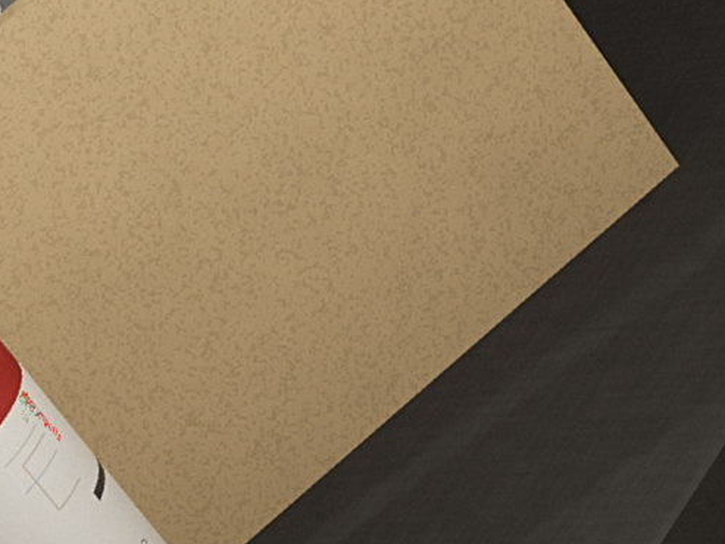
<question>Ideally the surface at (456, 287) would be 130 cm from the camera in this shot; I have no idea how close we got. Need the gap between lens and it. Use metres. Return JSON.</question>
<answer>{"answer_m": 1.59}</answer>
